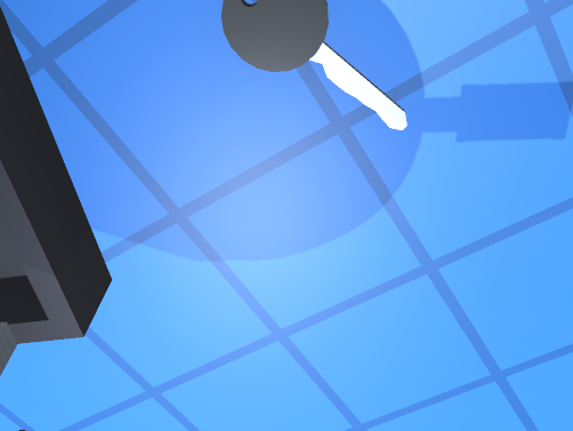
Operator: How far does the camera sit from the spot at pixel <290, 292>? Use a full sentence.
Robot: The distance between the lens and the spot at pixel <290, 292> is 0.188 m.
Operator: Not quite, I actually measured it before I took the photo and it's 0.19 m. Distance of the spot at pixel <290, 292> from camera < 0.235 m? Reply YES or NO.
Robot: YES
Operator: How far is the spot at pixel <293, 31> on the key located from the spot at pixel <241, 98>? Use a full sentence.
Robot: Measured point to point, the spot at pixel <293, 31> on the key and the spot at pixel <241, 98> are 0.024 m apart.
